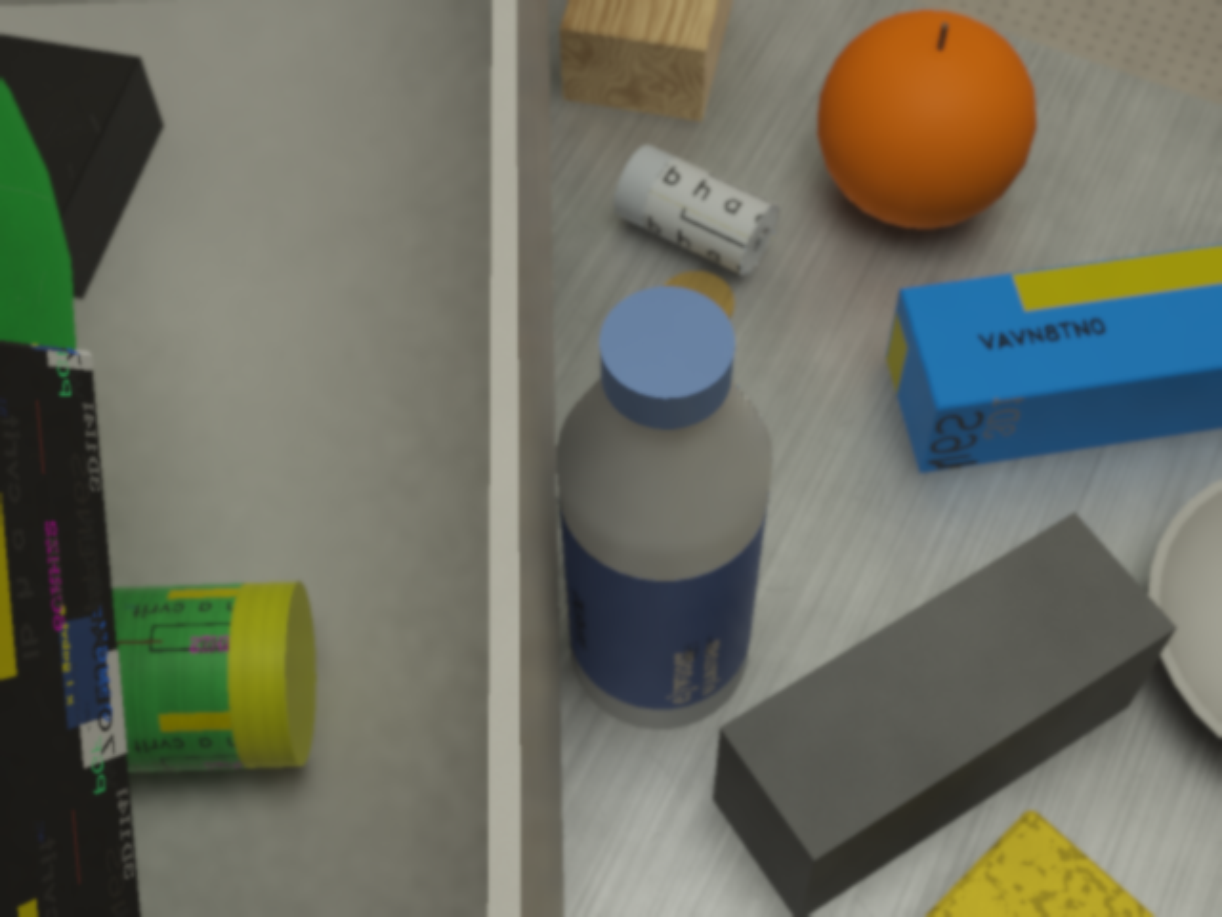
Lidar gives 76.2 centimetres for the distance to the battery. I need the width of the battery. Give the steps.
Depth = 76.2 cm (given)
Edge pixels: (678, 244), (711, 175)
Size in pixels = √((711 − 678)² + (244 − 175)²) = 76 px
Focal length ≈ 1770 px
Real size = depth × size in pixels / focal length = 76.2 × 76 / 1770 = 3.3 cm
